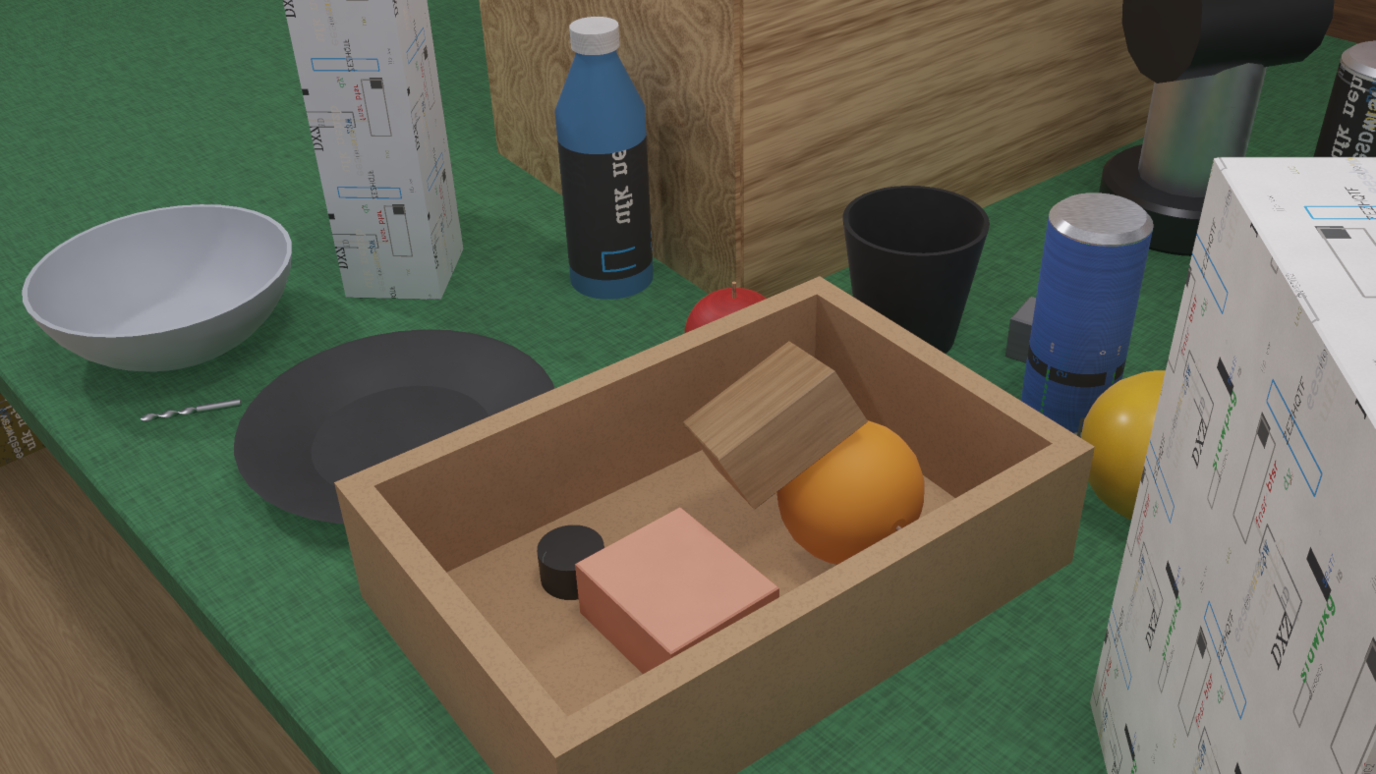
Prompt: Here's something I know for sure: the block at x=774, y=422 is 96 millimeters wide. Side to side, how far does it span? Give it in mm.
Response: In reality, the block at x=774, y=422 is 96 millimeters wide.

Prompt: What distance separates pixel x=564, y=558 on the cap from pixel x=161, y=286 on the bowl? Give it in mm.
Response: Measured point to point, pixel x=564, y=558 on the cap and pixel x=161, y=286 on the bowl are 558 millimeters apart.

